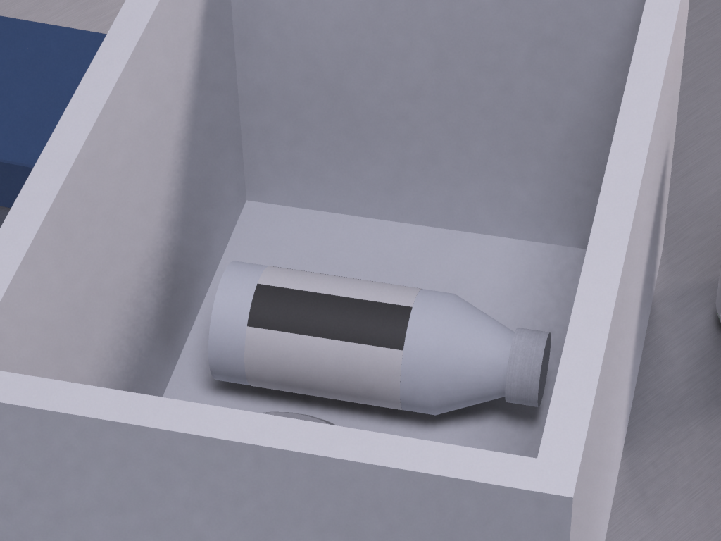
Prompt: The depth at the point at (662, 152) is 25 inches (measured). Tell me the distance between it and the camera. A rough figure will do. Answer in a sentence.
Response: It's 25 inches away.

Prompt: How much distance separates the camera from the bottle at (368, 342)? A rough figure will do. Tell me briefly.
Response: Depth: 25 inches.

